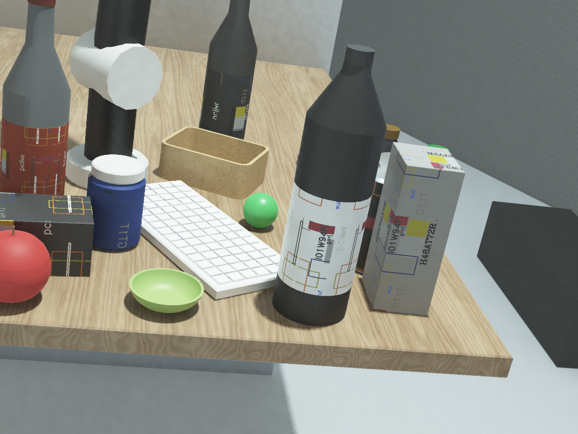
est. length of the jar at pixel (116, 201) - 0.118 m
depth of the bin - 1.267 m
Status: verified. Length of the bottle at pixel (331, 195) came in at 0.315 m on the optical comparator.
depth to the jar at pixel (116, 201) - 1.025 m
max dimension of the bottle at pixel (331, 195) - 0.315 m
